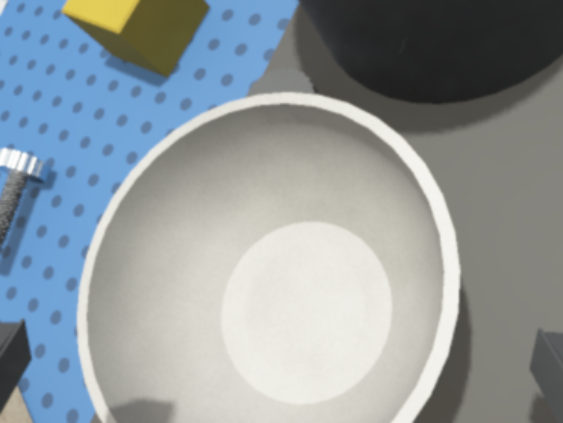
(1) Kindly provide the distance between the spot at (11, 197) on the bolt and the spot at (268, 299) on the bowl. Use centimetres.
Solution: 11
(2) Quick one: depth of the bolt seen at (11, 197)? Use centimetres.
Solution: 23.1
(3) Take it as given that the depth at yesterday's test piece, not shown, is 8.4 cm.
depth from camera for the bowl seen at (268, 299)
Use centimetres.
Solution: 18.5
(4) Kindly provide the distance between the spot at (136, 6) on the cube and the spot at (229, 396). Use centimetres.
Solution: 12.8
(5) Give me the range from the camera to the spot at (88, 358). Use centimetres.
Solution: 15.8
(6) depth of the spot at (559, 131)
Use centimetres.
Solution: 17.2
